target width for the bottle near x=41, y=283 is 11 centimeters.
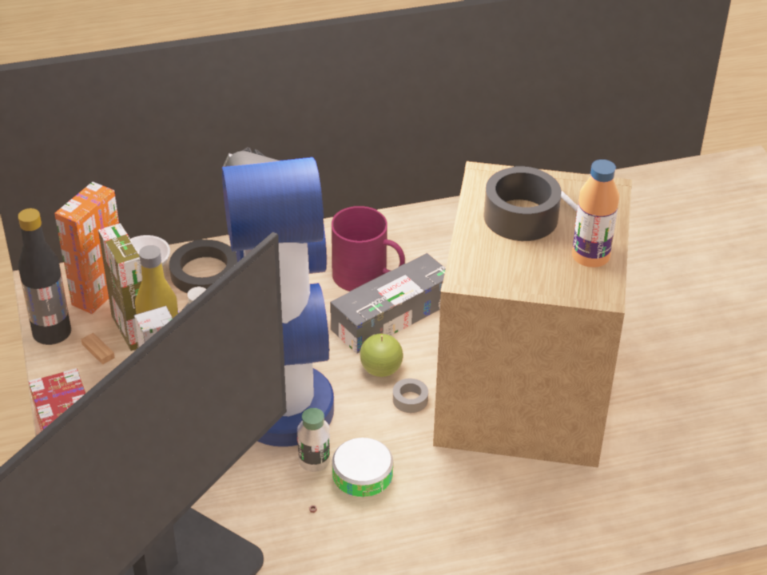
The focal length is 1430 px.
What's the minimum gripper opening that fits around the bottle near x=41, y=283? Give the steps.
Distance from the camera ≈ 211.2 cm
Endpoints: (21, 280), (61, 272)
Size in pixels = √((61 − 21)² + (280 − 272)²) = 41 px
Physical size = distance from the camera × size in pixels / focal length = 211.2 × 41 / 1430 = 6.1 cm
